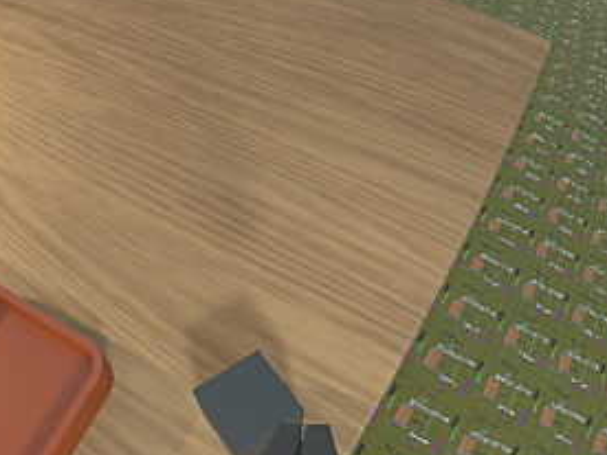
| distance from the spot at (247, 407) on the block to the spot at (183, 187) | 226 mm. |
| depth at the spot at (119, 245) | 394 mm. |
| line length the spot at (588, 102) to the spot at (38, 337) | 2124 mm. |
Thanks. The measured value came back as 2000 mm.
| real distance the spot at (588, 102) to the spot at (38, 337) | 2000 mm. |
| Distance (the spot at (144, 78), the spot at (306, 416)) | 390 mm. |
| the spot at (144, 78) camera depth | 508 mm. |
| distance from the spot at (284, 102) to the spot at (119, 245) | 216 mm. |
